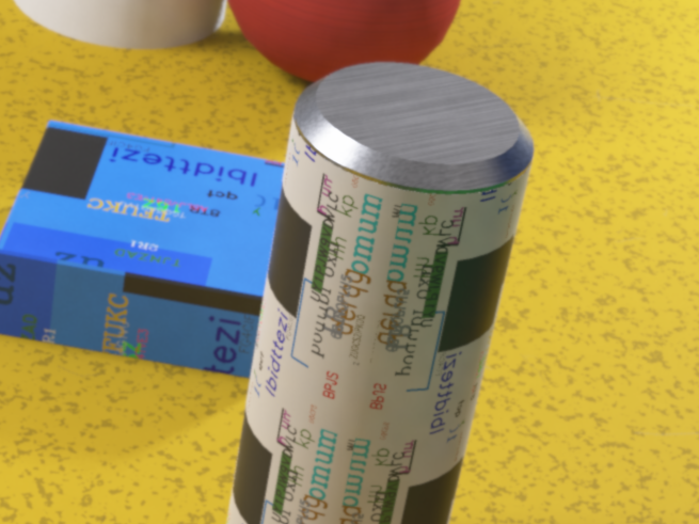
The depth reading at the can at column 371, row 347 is 49.5 cm.
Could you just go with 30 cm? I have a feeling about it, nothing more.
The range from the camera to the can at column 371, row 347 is 49.5 cm.
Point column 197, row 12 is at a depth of 79.8 cm.
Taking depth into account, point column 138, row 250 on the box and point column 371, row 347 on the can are 15.1 cm apart.
